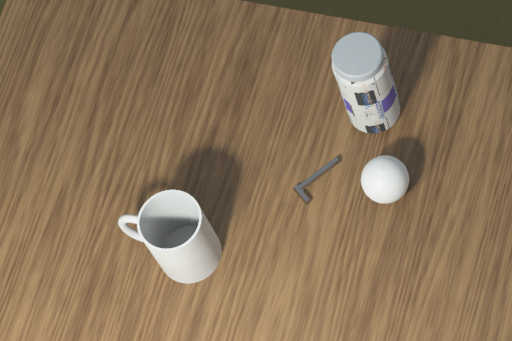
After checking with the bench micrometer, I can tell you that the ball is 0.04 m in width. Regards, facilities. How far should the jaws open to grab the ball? 0.04 m
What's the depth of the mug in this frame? roughly 1.5 m
